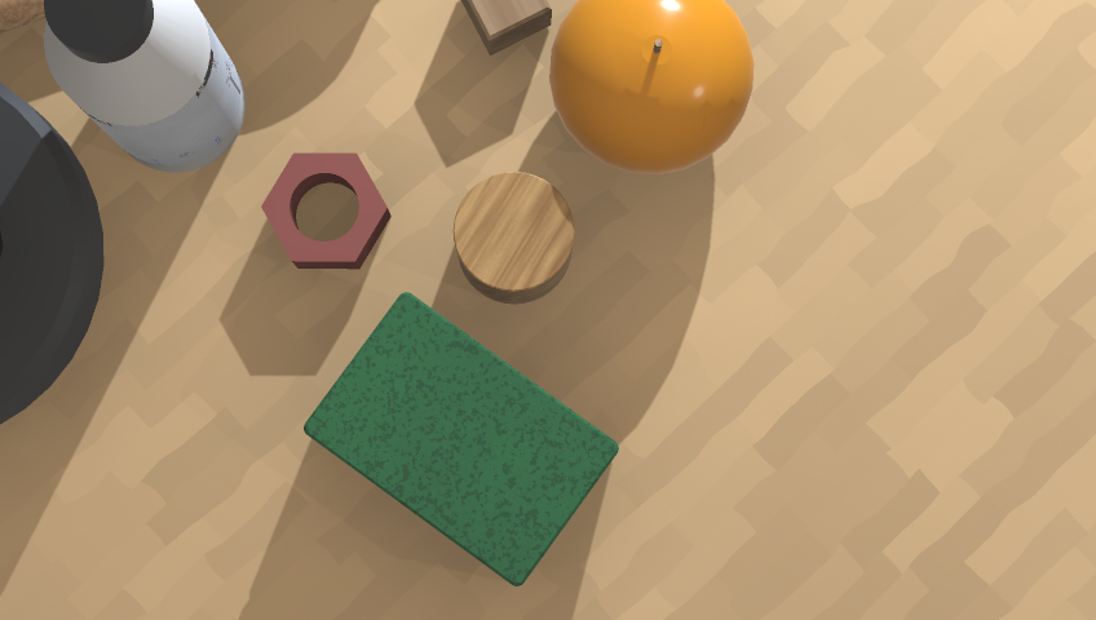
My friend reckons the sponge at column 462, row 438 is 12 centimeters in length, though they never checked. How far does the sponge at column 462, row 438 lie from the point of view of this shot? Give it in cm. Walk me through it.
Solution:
Real size ≈ 9.1 cm
Edge pixels: (353, 359), (569, 517)
Size in pixels = √((569 − 353)² + (517 − 359)²) = 268 px
Focal length ≈ 2060 px
Depth = focal length × real size ÷ size in pixels = 2060 × 9.1 ÷ 268 = 69.9 cm
